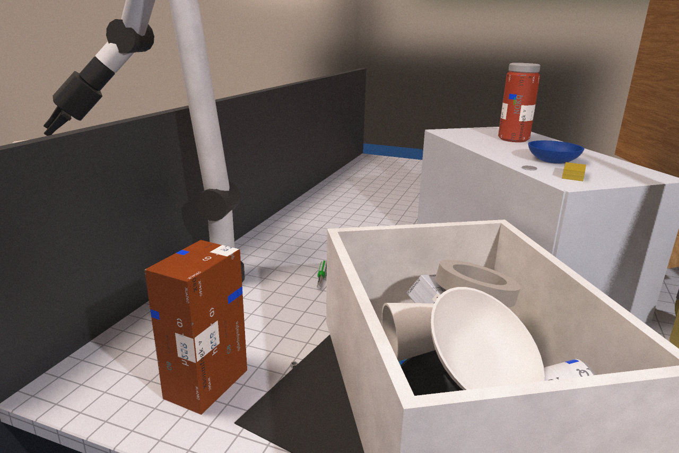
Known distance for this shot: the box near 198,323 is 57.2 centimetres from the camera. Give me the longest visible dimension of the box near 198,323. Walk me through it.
Depth = 57.2 cm (from the question)
Endpoints: (191, 244), (201, 414)
Apparent size = √((201 − 191)² + (414 − 244)²) = 170 px
Focal length ≈ 500 px
Real size = depth × apparent size ÷ focal length = 57.2 × 170 ÷ 500 = 19.4 cm
